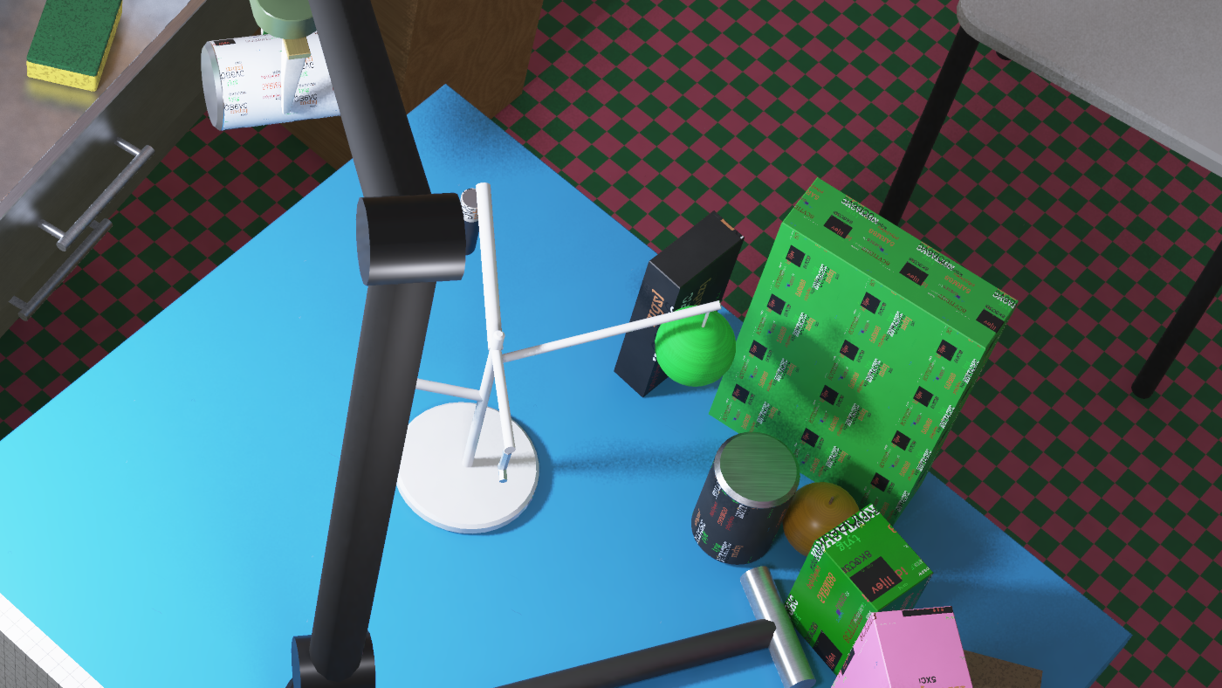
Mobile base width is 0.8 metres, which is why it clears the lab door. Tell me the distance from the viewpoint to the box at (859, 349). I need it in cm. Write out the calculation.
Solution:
True size: about 19.7 cm
Edge pixels: (755, 292), (957, 417)
Apparent size = sqrt((957 - 755)^2 + (417 - 292)^2) = 238 px
Focal length: about 2760 px
Depth = focal length * true size / apparent size = 2760 * 19.7 / 238 = 228.5 cm
